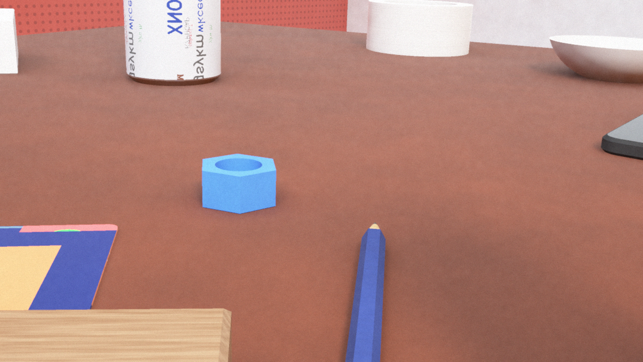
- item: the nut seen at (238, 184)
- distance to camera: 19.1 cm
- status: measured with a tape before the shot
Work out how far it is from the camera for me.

19.1 cm

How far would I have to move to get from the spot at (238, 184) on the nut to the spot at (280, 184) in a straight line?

about 3.1 cm

